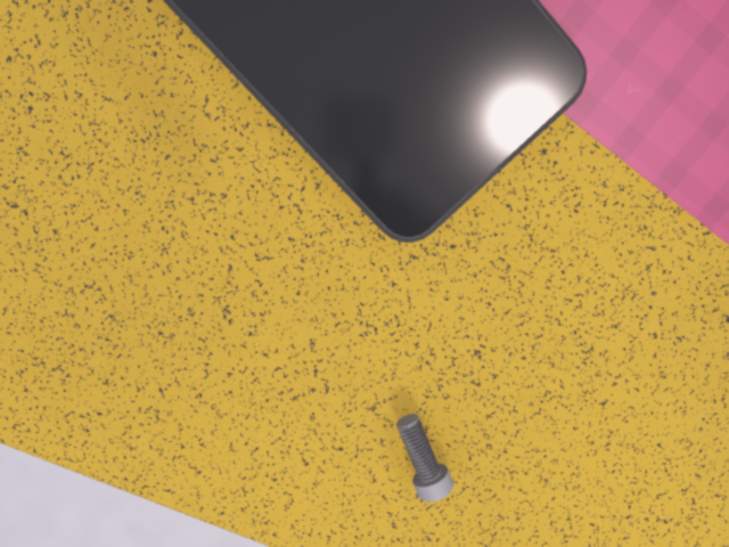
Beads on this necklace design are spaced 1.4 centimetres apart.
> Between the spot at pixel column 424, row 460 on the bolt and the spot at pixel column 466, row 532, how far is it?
3.8 centimetres
